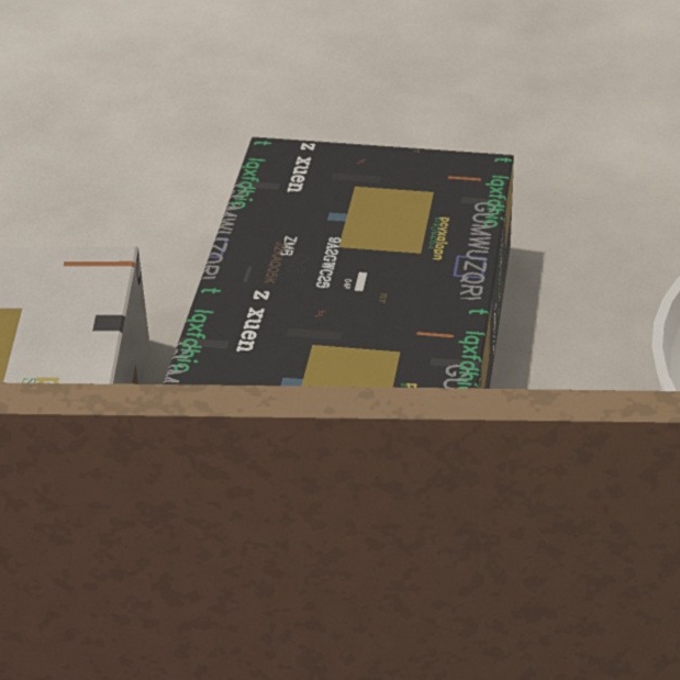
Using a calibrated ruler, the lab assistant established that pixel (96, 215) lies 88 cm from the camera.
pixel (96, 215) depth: 88 cm
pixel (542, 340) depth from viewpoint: 79.9 cm
